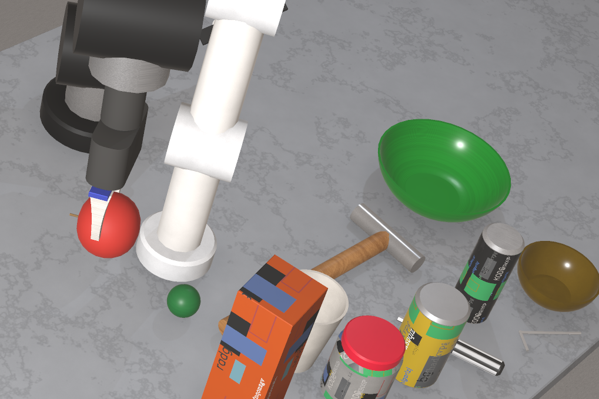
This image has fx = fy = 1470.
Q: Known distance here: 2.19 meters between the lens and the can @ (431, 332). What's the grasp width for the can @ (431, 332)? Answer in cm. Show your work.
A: Depth = 219.0 cm (as stated)
Edges: (402, 322), (452, 347)
Span in the image = √((452 − 402)² + (347 − 322)²) = 56 px
True span = depth × span in the image / focal length = 219.0 × 56 / 1470 = 8.3 cm
